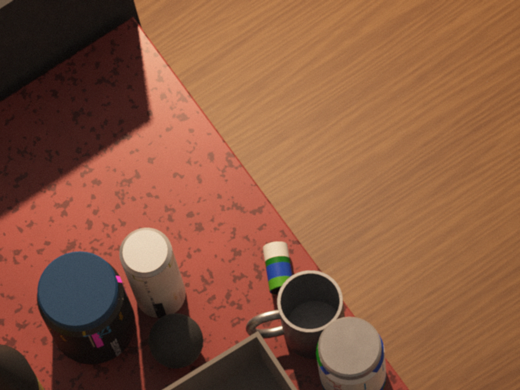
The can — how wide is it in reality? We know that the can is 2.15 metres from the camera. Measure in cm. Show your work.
Depth ≈ 215.0 cm (from the question)
Edges: (128, 280), (177, 264)
Apparent size = √((177 - 128)² + (280 - 264)²) = 52 px
Focal length ≈ 2140 px
Real size = depth · apparent size / focal length = 215.0 · 52 / 2140 = 5.2 cm
